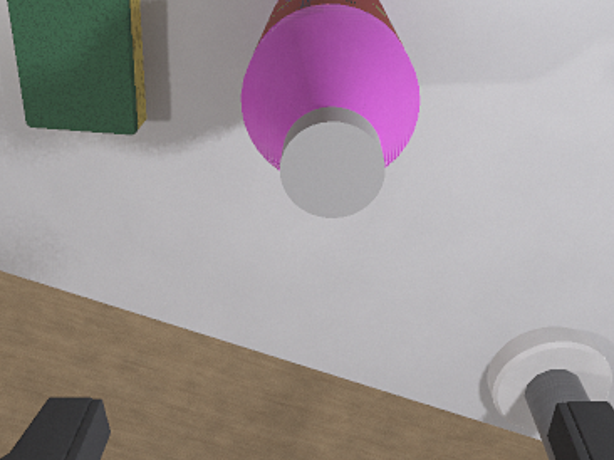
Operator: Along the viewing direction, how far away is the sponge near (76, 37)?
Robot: 0.324 m
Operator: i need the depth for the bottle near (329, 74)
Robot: 0.189 m
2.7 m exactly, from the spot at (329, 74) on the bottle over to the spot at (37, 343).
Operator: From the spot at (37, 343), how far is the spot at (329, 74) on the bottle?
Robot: 2.7 m
